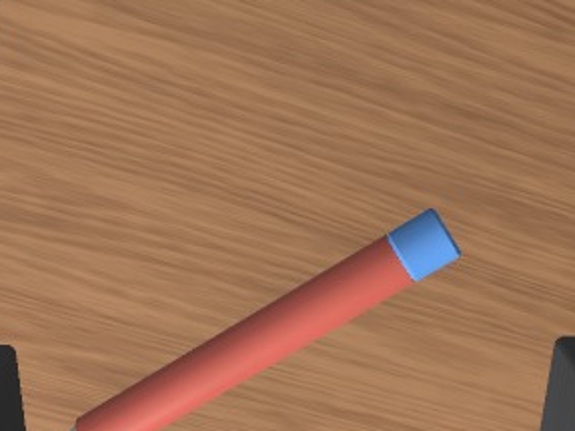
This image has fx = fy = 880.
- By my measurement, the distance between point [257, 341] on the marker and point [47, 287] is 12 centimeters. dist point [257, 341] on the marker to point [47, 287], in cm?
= 12
